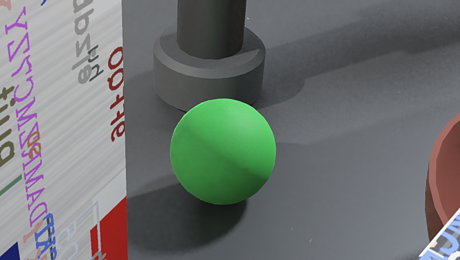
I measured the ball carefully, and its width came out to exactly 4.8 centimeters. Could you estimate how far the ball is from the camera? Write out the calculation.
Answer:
True size = 4.8 cm (your figure)
Edges: (176, 174), (270, 127)
Size in pixels = √((270 - 176)² + (174 - 127)²) = 105 px
Focal length ≈ 780 px
Depth = focal length · true size / size in pixels = 780 · 4.8 / 105 = 35.7 cm
